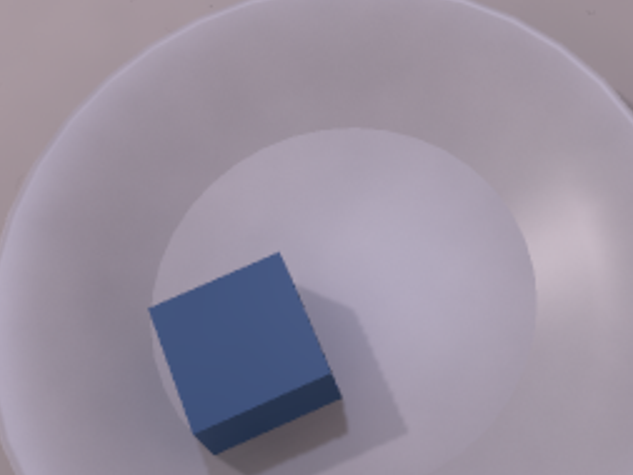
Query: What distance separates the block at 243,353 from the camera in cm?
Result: 33.2
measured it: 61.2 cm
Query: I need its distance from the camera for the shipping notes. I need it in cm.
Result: 61.2
